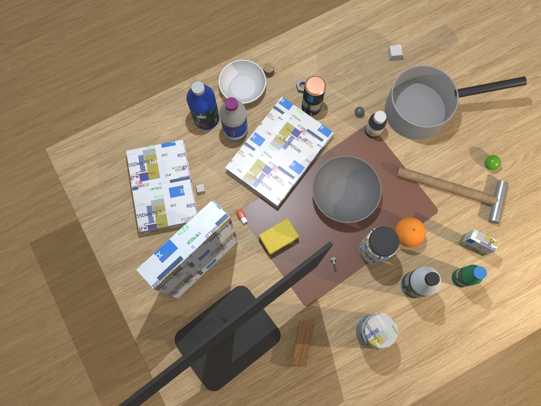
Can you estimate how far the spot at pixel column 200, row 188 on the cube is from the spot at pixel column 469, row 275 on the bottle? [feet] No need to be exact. 2 feet or so.
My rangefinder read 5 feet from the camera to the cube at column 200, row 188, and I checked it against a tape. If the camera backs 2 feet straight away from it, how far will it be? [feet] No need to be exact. That would be 7 feet.
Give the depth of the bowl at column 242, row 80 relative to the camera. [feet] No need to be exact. It's 5 feet away.
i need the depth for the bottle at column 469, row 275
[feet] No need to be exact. The camera is 5 feet from the bottle at column 469, row 275.
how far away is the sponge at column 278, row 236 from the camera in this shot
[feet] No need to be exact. It's 5 feet away.
